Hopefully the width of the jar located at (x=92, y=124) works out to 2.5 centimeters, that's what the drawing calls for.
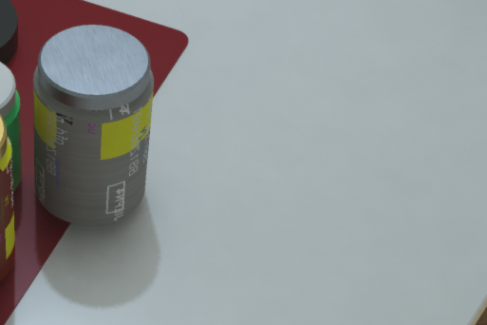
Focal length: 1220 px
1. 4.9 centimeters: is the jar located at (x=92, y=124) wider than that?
Yes.
